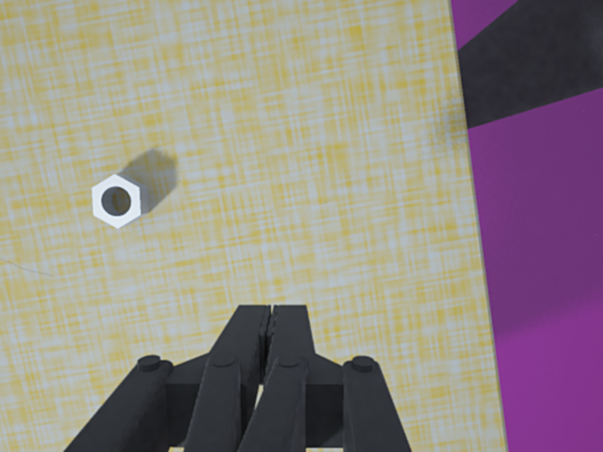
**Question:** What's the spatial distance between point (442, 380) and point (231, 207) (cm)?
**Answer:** About 12.3 cm.

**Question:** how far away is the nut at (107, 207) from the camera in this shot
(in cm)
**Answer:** About 17.7 cm.

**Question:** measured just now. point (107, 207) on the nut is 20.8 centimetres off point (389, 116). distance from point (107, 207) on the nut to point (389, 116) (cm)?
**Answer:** 20.8 cm.

